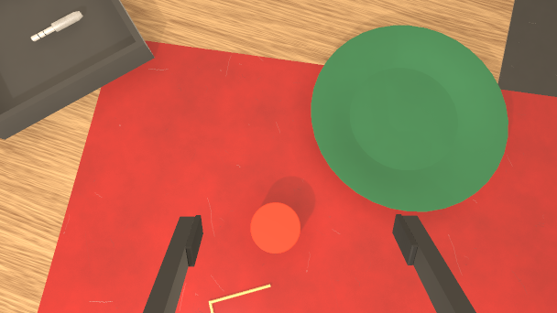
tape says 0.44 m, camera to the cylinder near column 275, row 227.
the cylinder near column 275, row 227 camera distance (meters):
0.44
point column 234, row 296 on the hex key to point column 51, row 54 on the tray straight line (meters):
0.457
